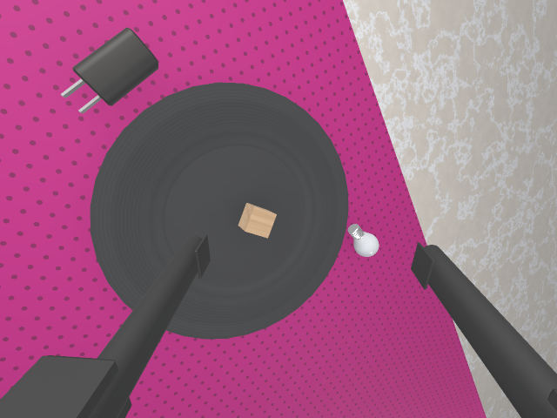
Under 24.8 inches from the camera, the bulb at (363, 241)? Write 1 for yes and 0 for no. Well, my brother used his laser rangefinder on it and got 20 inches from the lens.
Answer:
1
